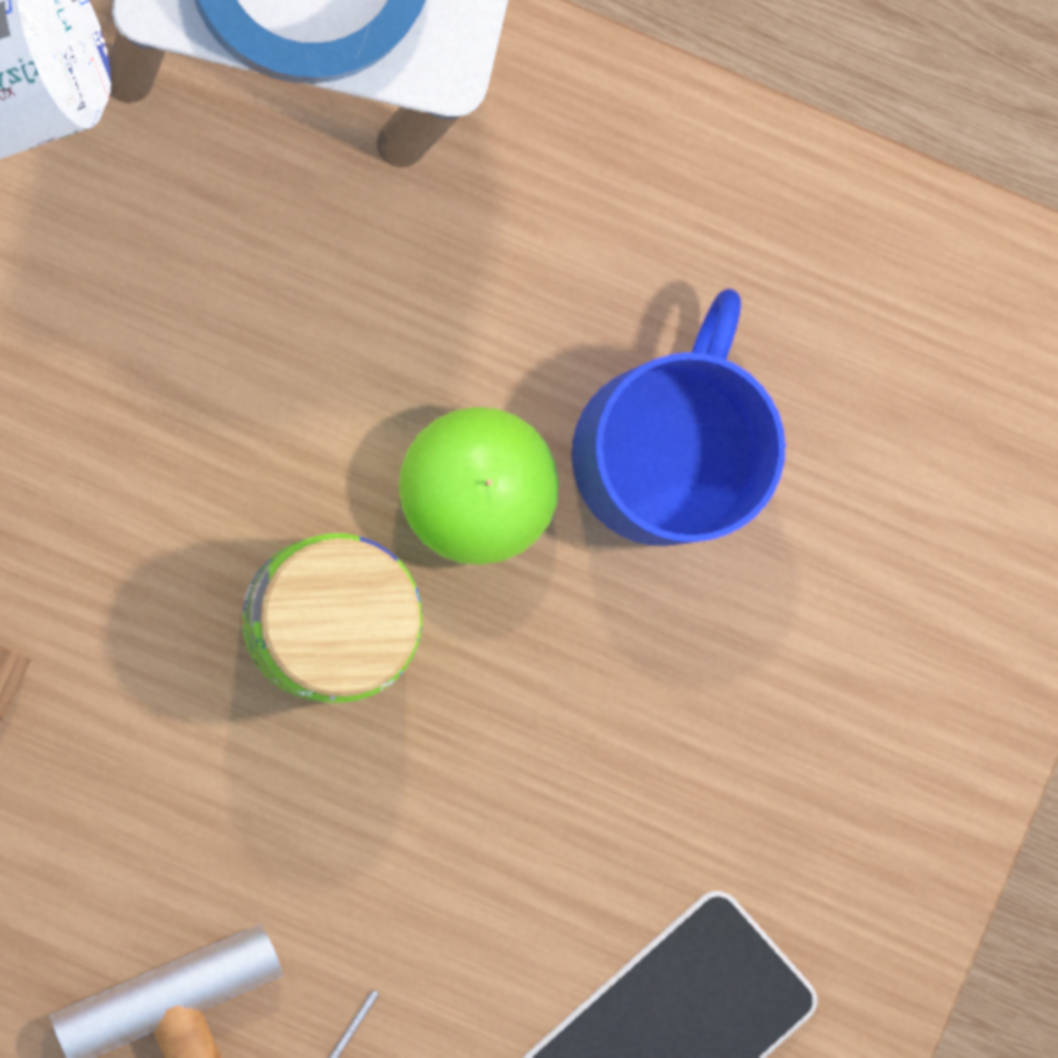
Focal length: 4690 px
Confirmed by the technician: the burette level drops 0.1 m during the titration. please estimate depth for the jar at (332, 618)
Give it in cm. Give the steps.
True span: about 8.3 cm
Endpoints: (243, 618), (421, 618)
Apparent span = 421 - 243 = 178 px
Depth = focal length * true span / apparent span = 4690 * 8.3 / 178 = 218.7 cm
